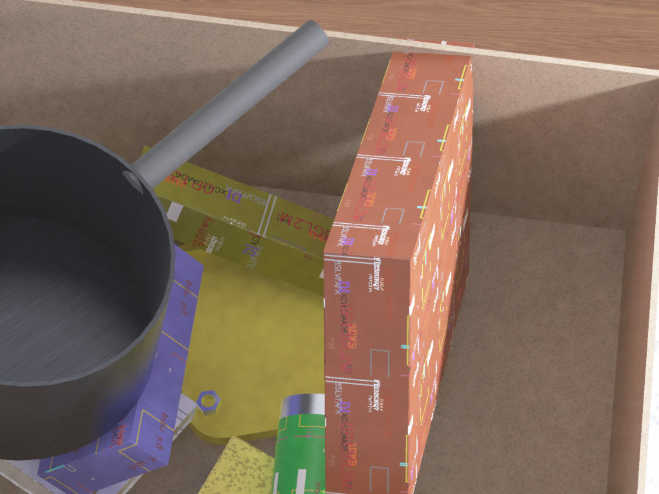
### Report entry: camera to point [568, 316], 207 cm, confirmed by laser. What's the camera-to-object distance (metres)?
2.07 meters

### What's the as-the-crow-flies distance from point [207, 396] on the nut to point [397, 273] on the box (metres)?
roughly 0.34 meters

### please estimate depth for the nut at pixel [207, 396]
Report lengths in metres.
roughly 1.99 meters

